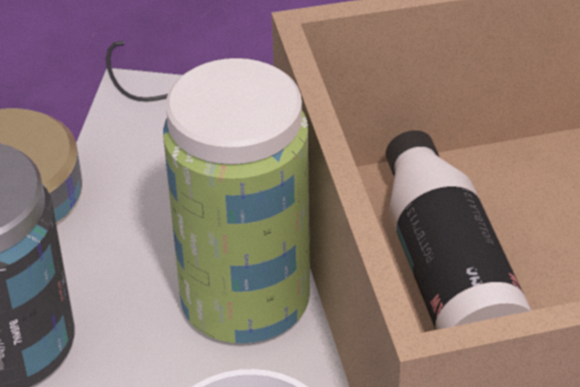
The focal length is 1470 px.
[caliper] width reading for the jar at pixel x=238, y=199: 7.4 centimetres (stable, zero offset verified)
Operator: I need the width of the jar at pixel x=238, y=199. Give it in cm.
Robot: 7.4 centimetres.
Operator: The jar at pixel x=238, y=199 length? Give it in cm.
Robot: 16.6 centimetres.
